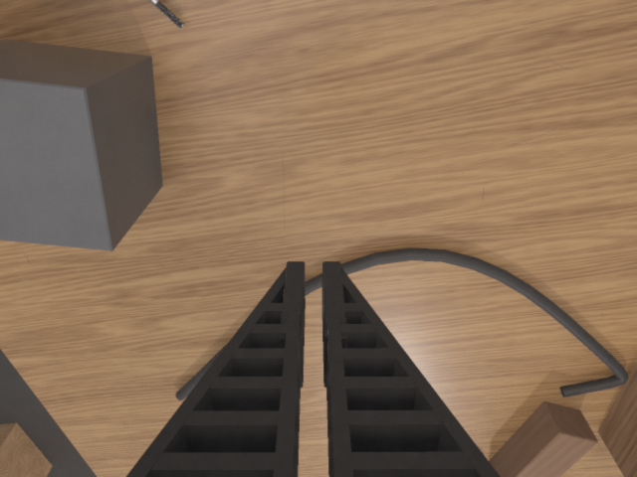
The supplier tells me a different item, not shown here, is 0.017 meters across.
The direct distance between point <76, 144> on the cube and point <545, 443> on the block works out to 0.309 meters.
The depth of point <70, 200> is 0.155 meters.
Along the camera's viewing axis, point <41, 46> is 0.179 meters out.
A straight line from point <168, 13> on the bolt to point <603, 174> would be 0.207 meters long.
